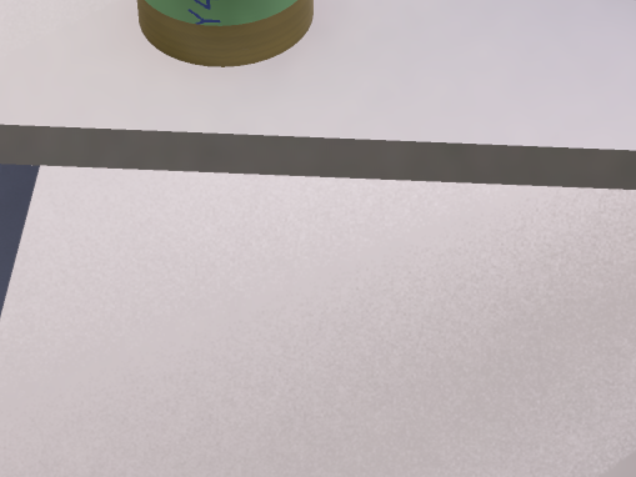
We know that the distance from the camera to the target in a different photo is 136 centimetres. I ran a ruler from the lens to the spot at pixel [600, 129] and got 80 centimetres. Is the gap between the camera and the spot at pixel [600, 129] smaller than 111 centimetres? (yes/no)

yes

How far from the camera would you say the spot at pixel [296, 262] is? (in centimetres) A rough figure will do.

111

